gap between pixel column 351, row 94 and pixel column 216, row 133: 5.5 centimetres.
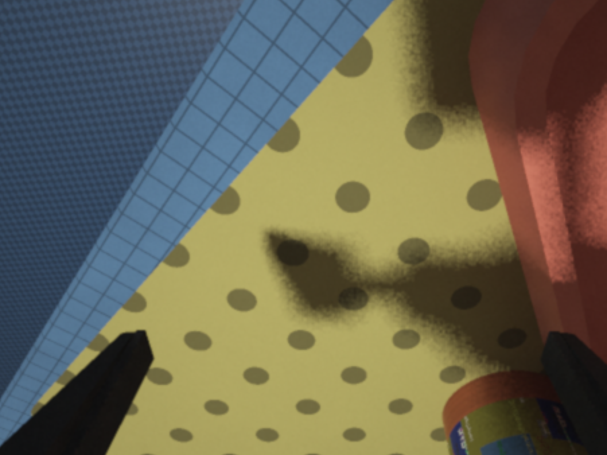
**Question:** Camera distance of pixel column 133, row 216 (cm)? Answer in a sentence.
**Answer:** The depth is 20.5 centimetres.

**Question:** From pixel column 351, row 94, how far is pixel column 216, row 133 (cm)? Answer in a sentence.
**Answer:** That's given as 5.5 centimetres.

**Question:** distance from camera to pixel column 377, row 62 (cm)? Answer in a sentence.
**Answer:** It's 16.4 centimetres away.

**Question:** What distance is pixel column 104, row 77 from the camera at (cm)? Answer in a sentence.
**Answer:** It's 101.1 centimetres away.

